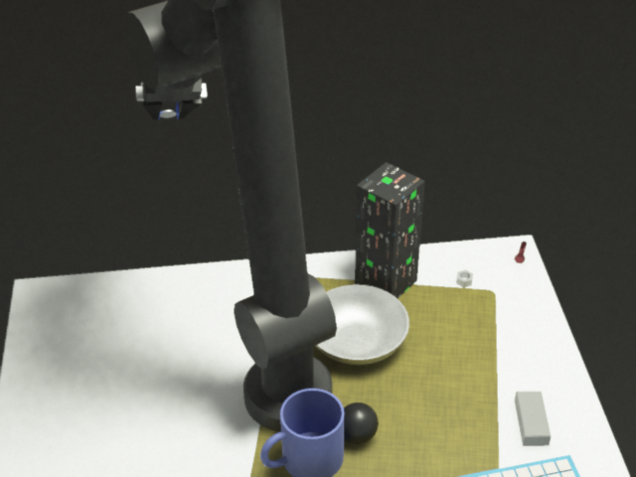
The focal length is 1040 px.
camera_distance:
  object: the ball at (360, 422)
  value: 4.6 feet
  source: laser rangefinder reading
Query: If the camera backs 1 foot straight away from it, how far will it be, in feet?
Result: 5.6 feet
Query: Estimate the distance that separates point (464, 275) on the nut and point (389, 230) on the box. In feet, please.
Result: 0.7 feet
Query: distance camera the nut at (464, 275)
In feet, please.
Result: 5.5 feet
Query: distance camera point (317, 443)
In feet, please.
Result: 4.4 feet
